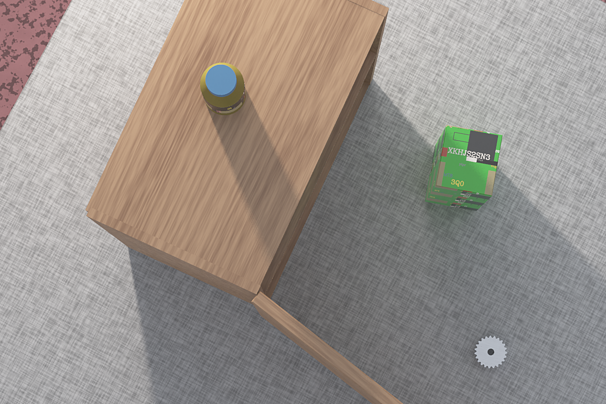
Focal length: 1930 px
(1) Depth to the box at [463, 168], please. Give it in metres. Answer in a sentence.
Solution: It's roughly 2.23 metres from the lens.
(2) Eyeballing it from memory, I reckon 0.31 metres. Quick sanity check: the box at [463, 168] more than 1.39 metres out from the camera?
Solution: yes
